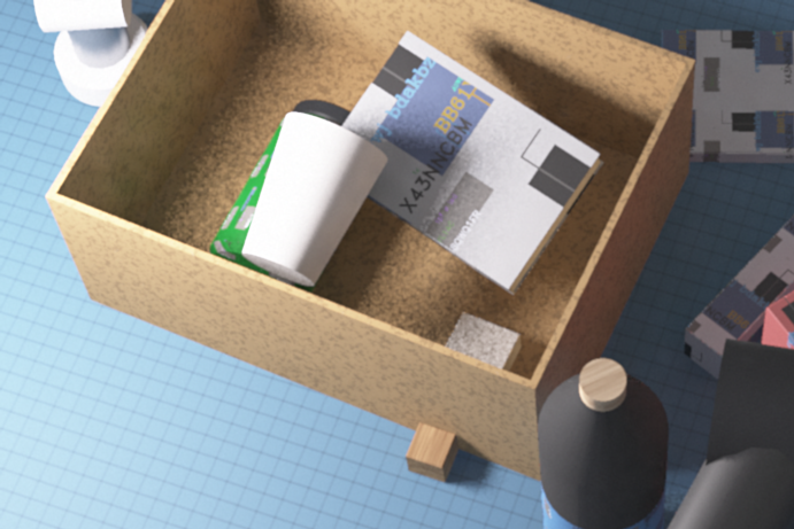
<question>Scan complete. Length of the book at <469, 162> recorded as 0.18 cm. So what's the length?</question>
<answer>Roughly 0.18 m. The 0.18 cm figure must have the wrong number or unit.</answer>
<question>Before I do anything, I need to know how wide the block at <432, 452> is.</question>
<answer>0.03 m.</answer>
